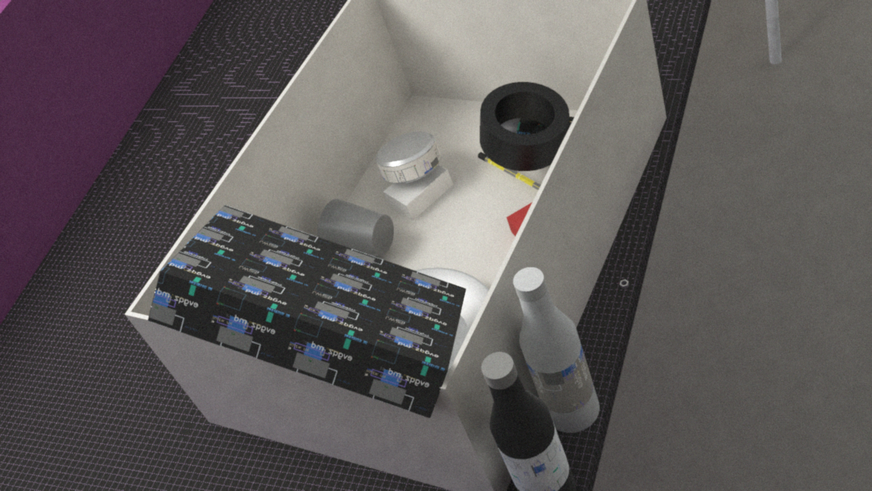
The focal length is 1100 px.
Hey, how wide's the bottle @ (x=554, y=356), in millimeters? 58 mm.
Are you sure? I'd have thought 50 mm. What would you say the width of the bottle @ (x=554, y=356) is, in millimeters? 58 mm.
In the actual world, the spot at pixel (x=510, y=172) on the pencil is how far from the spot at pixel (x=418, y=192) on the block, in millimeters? 128 mm.
